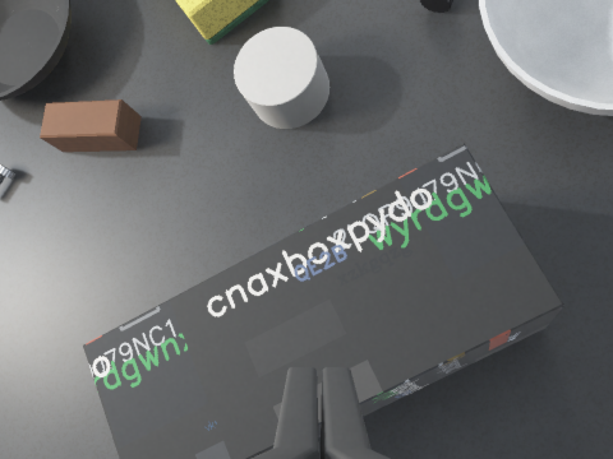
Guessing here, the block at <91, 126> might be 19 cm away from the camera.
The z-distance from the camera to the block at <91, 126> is 41.8 cm.
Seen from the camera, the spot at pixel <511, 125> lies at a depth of 38.1 cm.
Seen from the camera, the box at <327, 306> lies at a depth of 29.4 cm.
